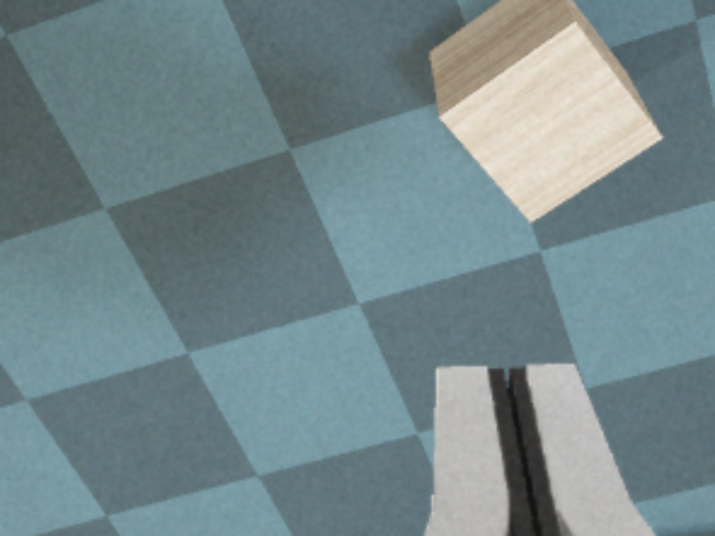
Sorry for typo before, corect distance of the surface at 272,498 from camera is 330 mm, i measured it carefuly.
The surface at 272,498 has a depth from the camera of 330 mm.
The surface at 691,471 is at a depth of 323 mm.
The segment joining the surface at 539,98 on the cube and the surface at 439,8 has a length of 40 mm.
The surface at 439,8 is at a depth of 234 mm.
